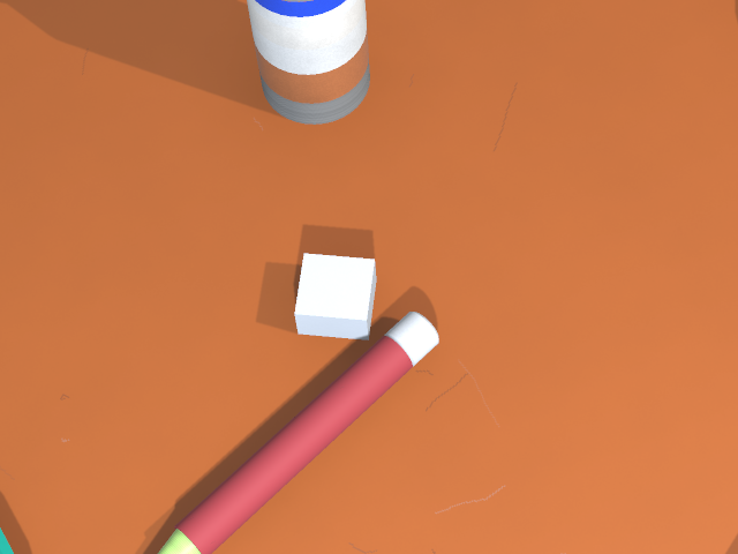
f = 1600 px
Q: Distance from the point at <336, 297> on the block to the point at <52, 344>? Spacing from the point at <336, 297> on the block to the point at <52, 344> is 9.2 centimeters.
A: 9.2 centimeters
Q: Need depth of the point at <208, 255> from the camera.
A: 51.9 centimeters
